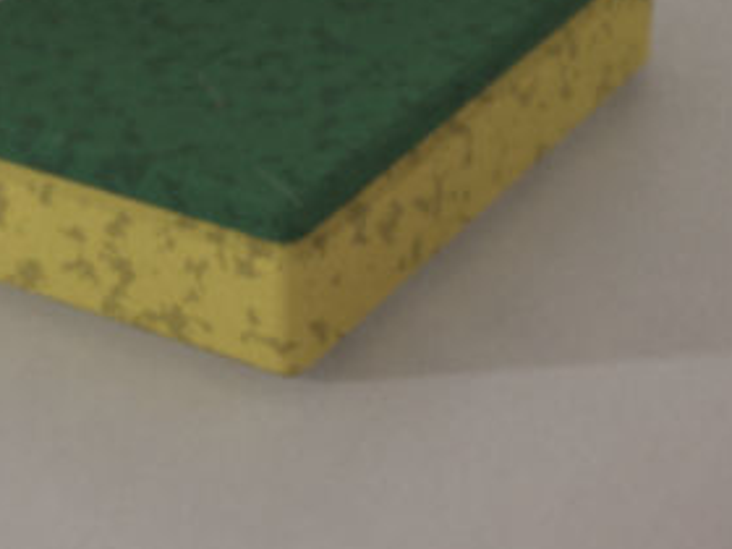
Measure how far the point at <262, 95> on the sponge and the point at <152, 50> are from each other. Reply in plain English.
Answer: Straight-line distance, the point at <262, 95> on the sponge to the point at <152, 50>: 1.9 cm.
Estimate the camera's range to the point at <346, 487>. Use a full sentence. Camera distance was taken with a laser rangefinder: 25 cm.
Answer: The camera sees the point at <346, 487> at a depth of 25 cm.
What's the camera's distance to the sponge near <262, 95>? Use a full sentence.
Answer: Seen from the camera, the sponge near <262, 95> lies at a depth of 27.6 cm.
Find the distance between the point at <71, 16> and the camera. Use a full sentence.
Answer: The point at <71, 16> has a depth from the camera of 29.6 cm.
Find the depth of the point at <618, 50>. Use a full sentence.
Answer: The point at <618, 50> is at a depth of 32.3 cm.
